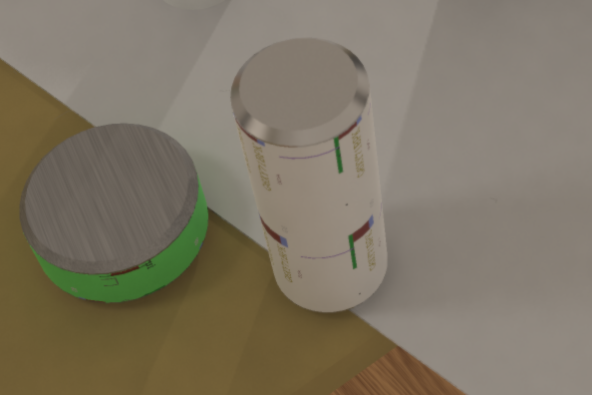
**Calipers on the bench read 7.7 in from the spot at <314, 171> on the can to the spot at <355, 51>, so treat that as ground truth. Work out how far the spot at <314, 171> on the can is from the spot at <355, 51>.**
7.7 in

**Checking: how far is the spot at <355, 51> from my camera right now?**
about 25.4 in

